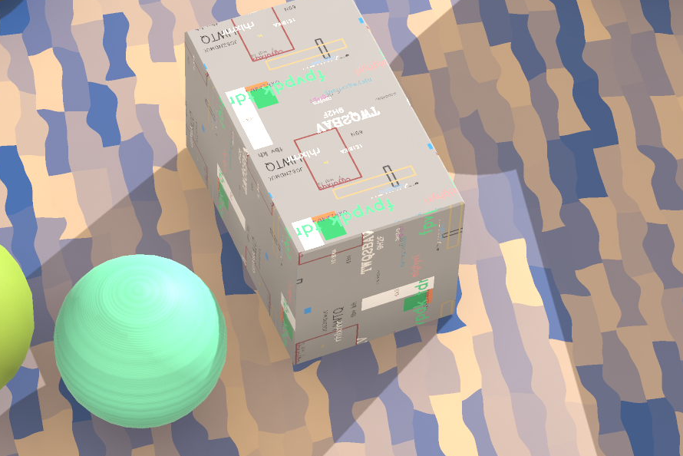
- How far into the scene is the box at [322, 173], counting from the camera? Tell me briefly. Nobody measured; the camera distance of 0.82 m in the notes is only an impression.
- Somewhere near 1.24 m.
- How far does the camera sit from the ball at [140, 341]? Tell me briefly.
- It's roughly 1.21 m from the lens.
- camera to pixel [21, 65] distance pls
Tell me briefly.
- Pixel [21, 65] sits about 1.37 m away.
